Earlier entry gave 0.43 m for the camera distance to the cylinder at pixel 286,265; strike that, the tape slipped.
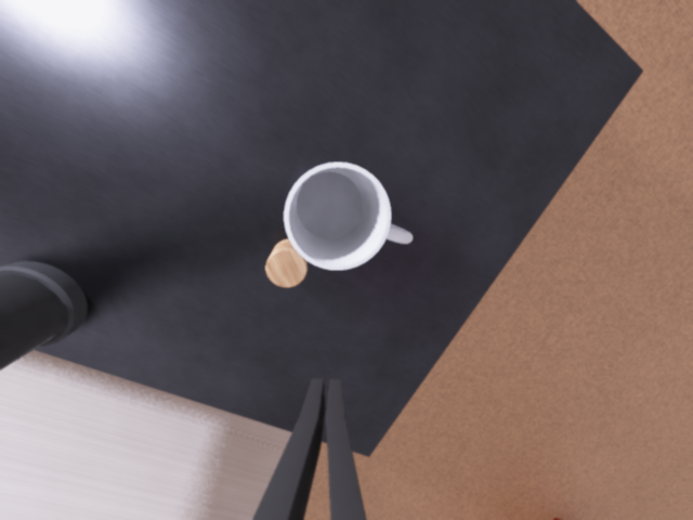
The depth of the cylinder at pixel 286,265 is 0.26 m.
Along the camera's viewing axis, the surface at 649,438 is 1.447 m out.
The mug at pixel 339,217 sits 0.298 m from the camera.
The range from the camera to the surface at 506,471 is 1.379 m.
